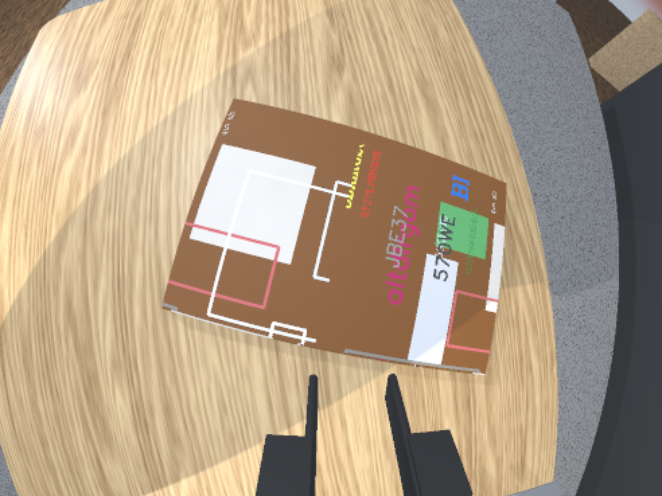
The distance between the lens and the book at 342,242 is 18.6 cm.
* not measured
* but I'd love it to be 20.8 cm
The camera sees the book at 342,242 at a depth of 18.6 cm.
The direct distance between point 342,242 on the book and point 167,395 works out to 13.9 cm.
